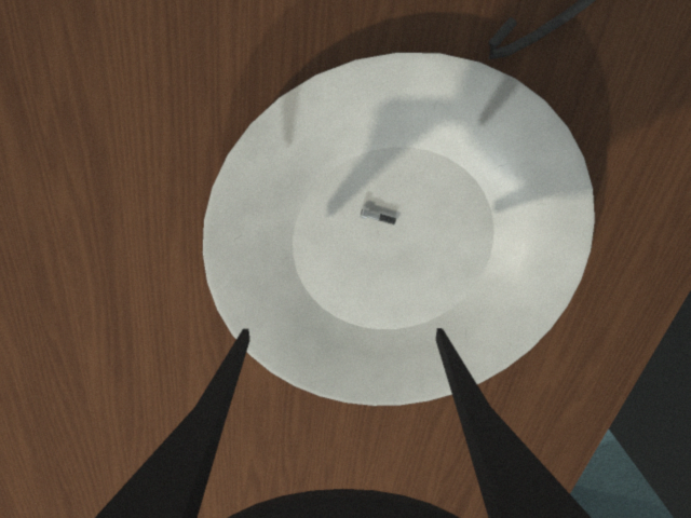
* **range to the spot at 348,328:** 24 centimeters
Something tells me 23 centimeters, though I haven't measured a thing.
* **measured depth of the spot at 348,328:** 24 centimeters
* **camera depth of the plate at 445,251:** 22 centimeters
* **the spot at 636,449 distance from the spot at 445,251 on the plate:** 68 centimeters
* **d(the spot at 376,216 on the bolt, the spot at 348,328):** 7 centimeters
